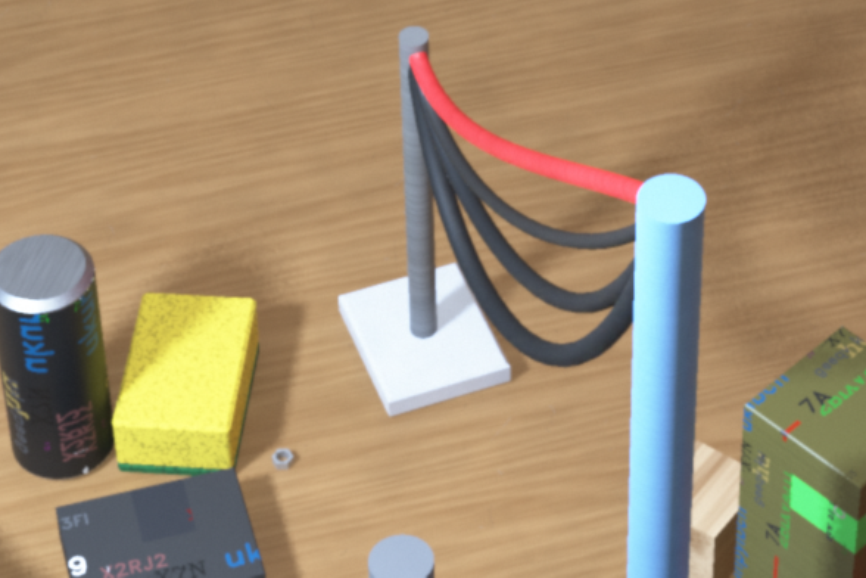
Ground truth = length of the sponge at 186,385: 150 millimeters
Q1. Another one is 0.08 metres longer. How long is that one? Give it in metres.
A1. 0.23 metres

